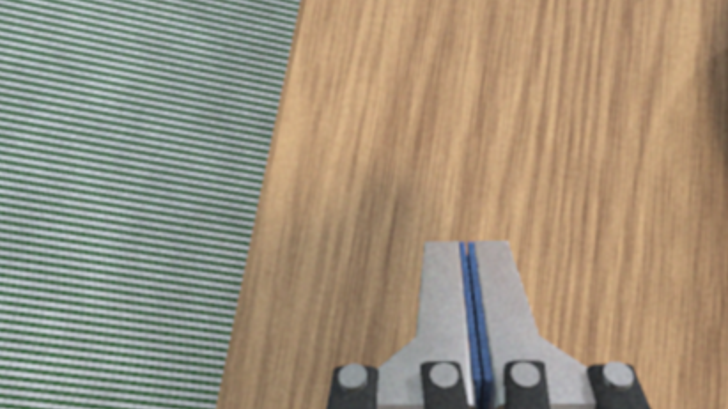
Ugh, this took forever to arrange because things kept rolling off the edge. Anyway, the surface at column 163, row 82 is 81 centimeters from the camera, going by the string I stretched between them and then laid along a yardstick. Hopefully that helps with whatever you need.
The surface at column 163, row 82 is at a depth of 81 centimeters.
